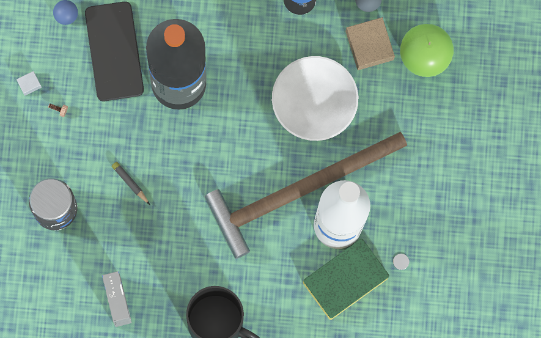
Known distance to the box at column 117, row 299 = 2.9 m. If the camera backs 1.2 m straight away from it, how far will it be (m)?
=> 4.1 m.
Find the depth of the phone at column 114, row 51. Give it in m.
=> 3.03 m.
